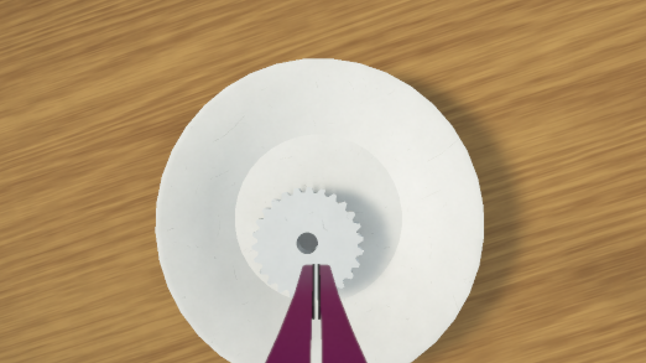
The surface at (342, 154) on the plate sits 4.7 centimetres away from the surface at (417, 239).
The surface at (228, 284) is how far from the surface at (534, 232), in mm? 130
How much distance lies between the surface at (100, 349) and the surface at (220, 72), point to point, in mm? 133
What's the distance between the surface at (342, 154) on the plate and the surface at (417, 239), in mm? 47
